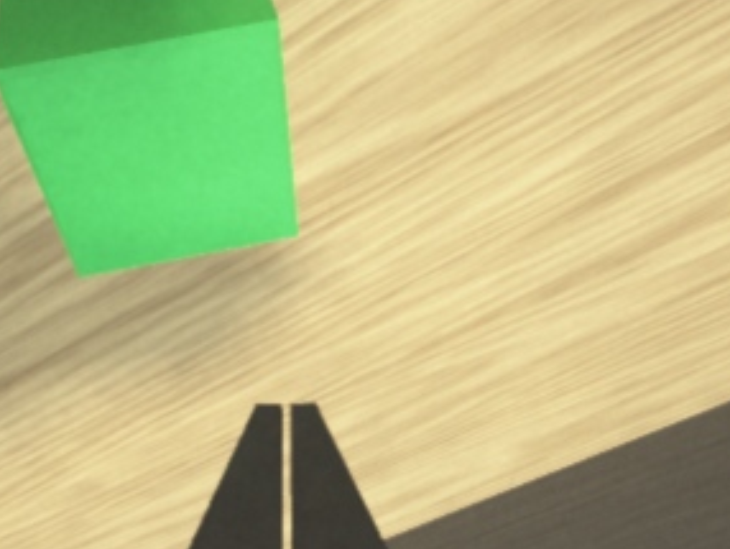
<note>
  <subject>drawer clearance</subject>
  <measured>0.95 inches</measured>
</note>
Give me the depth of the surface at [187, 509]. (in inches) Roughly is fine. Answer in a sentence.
It's about 12 inches away.

